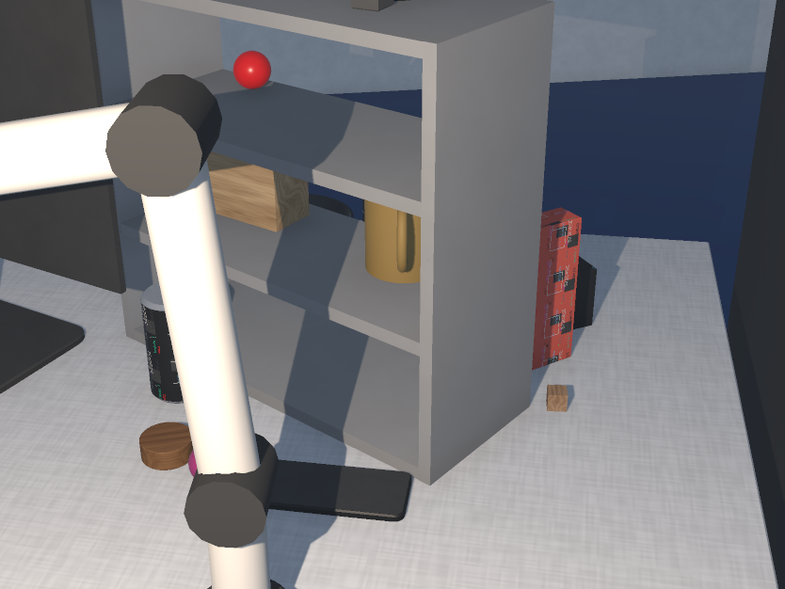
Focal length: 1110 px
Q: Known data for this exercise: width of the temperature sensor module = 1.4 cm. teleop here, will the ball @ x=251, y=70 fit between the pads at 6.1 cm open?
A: Yes.
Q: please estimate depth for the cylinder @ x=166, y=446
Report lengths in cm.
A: Approx. 110.6 cm.
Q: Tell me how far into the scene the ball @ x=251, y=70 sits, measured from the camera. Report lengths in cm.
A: Approx. 122.5 cm.
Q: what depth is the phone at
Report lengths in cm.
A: Approx. 105.7 cm.
